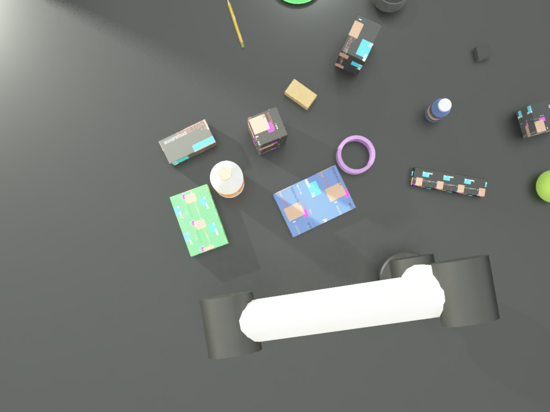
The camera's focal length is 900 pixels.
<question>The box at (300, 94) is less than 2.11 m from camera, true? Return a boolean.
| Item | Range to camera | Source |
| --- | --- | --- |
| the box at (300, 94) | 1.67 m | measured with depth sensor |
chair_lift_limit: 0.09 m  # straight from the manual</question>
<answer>True</answer>
